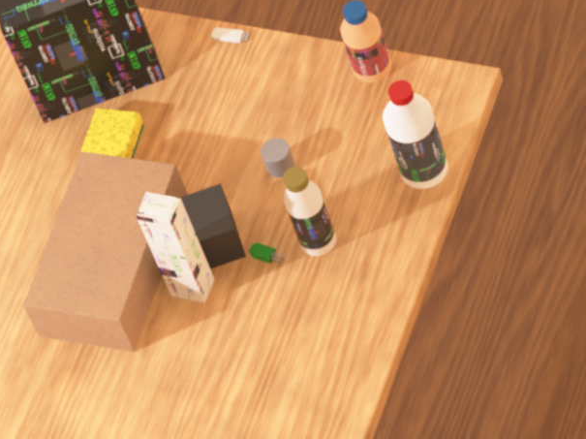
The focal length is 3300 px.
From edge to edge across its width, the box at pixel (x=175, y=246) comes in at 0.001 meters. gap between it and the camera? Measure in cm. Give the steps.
0.001 meters can't be right, so I'll go by the picture.
Real size ≈ 5.7 cm
Edges: (154, 256), (196, 238)
Apparent size = √((196 - 154)² + (256 - 238)²) = 46 px
Depth = focal length · real size / apparent size = 3300 · 5.7 / 46 = 408.9 cm
